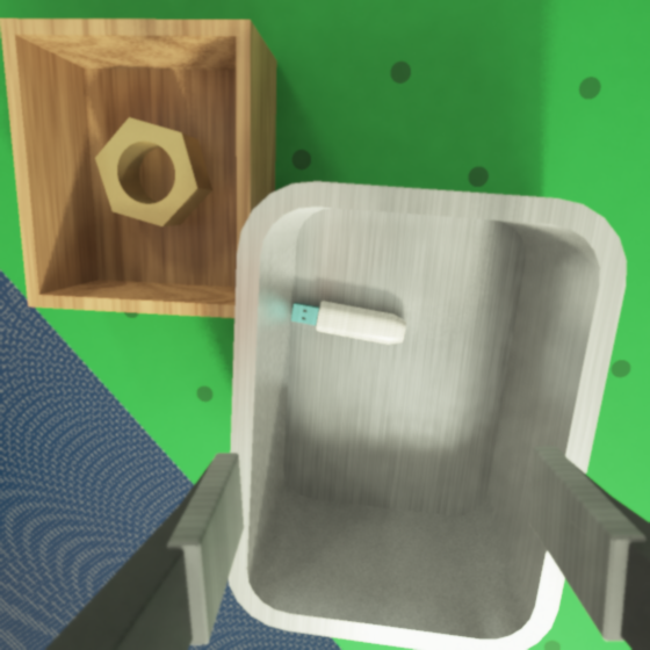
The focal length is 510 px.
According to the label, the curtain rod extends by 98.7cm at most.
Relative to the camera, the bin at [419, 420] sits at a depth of 24.2cm.
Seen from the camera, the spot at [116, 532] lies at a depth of 125.2cm.
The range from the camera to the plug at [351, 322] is 22.4cm.
